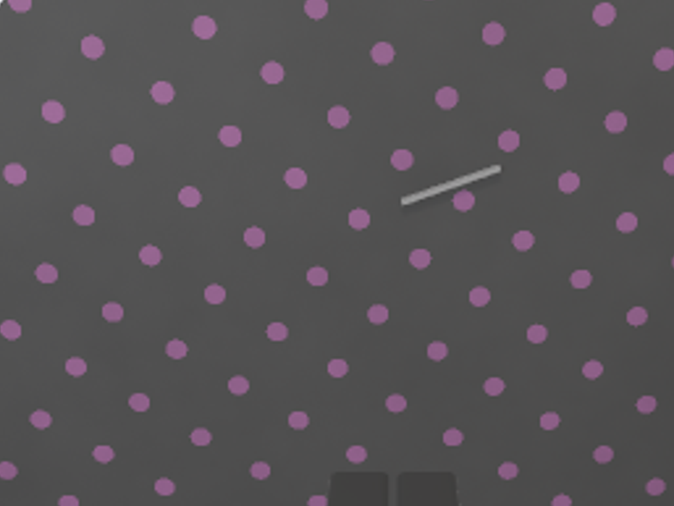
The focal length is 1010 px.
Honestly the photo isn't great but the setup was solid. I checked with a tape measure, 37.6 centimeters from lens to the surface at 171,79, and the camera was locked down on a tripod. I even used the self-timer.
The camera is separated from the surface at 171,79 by 37.6 centimeters.
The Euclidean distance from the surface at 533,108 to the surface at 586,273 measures 7.2 centimeters.
